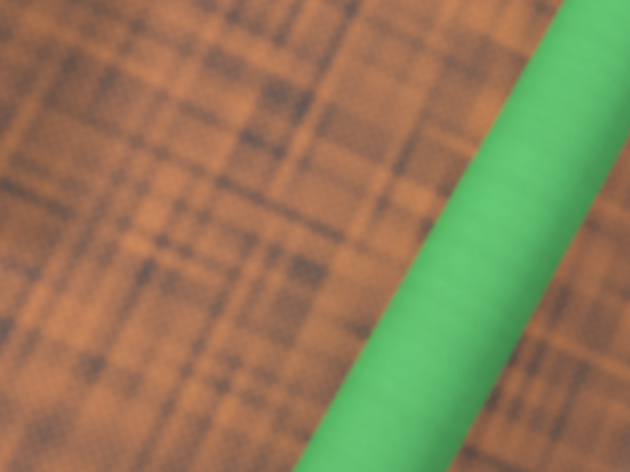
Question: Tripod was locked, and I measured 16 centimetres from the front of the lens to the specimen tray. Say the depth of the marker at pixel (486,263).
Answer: 10.5 centimetres

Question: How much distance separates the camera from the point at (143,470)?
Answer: 11.4 centimetres

